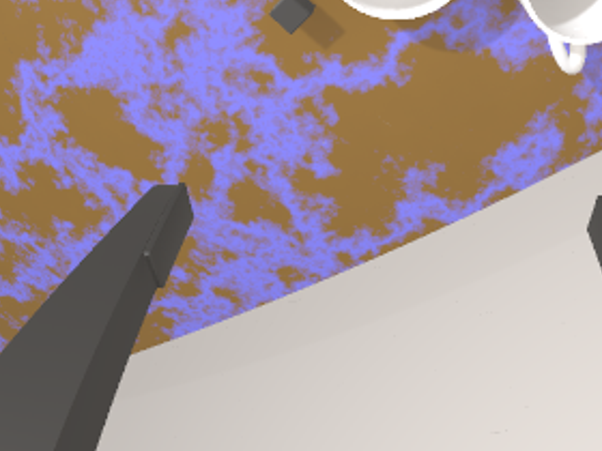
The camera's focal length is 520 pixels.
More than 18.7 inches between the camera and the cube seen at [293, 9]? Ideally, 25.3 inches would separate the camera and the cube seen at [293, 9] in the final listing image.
no
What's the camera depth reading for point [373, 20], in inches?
The depth is 14.1 inches.
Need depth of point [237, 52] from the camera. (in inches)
Looks like 15.5 inches.
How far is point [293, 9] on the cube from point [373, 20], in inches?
Somewhere around 2.4 inches.
